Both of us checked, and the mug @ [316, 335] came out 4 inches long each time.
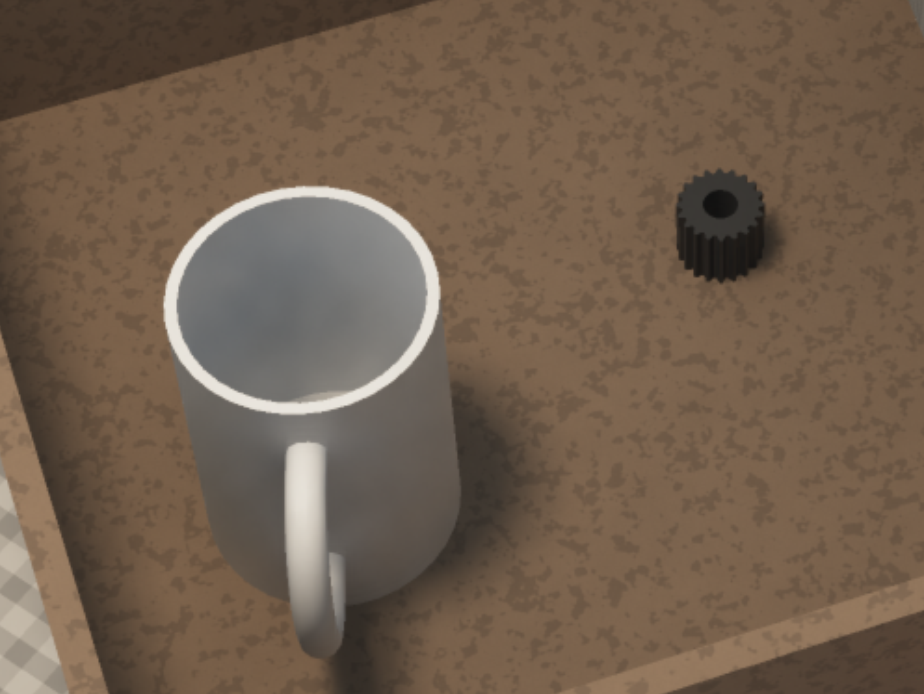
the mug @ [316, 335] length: 4 inches.
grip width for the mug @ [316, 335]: 2 inches.
